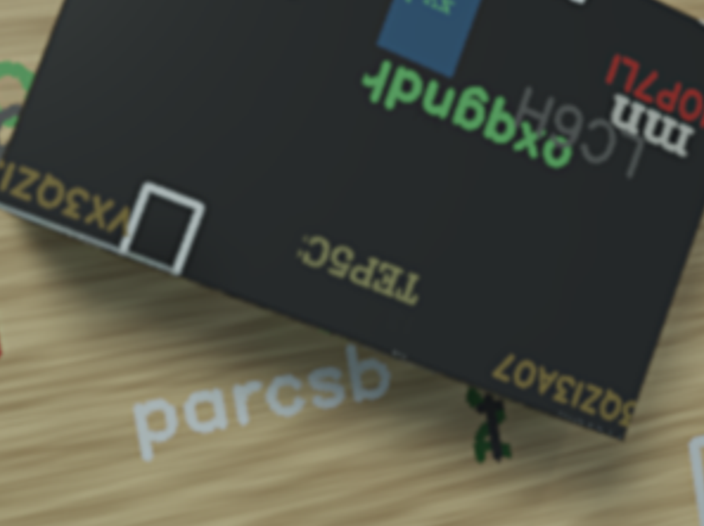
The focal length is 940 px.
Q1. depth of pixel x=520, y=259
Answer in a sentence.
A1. The distance between the lens and pixel x=520, y=259 is 20 centimeters.

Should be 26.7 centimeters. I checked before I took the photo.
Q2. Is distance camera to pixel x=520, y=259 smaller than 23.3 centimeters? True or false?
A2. False

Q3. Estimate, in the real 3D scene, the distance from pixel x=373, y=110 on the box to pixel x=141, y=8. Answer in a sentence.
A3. From pixel x=373, y=110 on the box to pixel x=141, y=8 it is 6.6 centimeters.

